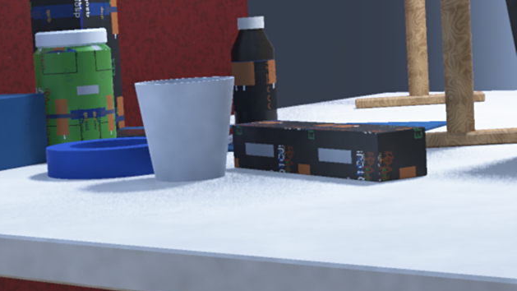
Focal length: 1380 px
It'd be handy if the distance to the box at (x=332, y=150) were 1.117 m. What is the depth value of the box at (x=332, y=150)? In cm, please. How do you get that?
Real size ≈ 4.4 cm
Edge pixels: (328, 177), (330, 123)
Size in pixels = √((330 − 328)² + (177 − 123)²) = 54 px
Depth = focal length × real size / size in pixels = 1380 × 4.4 / 54 = 112.4 cm
